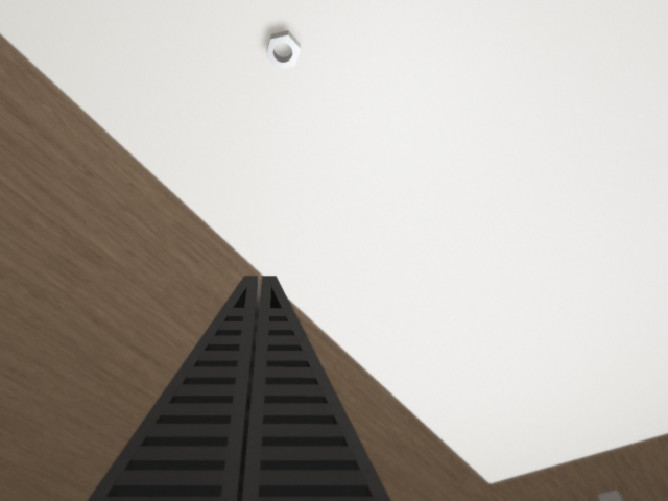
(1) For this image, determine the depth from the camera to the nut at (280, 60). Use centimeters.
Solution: It's roughly 32 cm from the lens.
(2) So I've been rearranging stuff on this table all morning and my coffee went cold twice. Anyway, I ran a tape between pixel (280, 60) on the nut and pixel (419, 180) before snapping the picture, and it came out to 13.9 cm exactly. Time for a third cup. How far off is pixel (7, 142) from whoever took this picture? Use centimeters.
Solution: The camera is 114.4 cm from pixel (7, 142).
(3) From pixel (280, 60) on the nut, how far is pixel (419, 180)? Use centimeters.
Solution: I'll go with the given 13.9 cm.
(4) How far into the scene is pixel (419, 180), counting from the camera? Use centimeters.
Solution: 39 cm.
